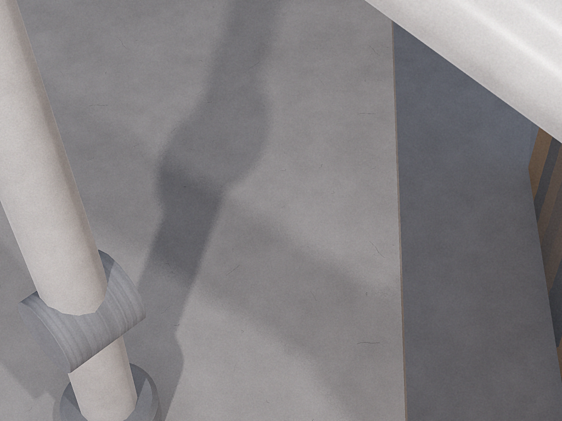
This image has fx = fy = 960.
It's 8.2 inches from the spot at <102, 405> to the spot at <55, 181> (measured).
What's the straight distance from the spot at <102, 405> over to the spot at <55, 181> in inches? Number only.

8.2

